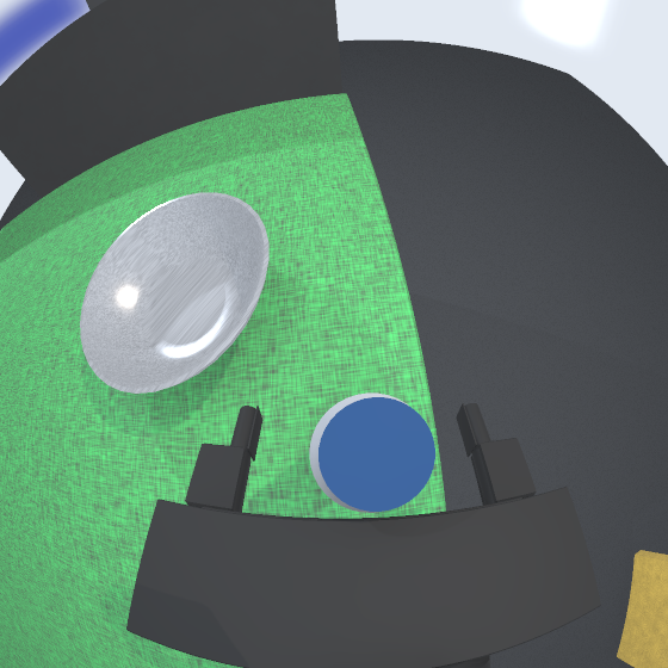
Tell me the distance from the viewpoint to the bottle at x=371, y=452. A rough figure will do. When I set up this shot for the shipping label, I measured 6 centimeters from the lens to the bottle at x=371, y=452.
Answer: 6 centimeters
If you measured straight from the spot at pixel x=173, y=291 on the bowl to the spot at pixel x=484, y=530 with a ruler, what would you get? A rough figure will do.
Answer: 21 centimeters
